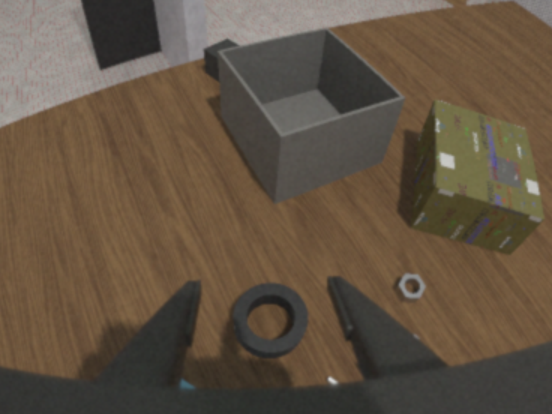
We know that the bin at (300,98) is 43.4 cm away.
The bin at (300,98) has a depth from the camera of 43.4 cm.
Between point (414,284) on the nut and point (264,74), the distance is 25.2 cm.
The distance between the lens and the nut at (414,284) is 30.8 cm.
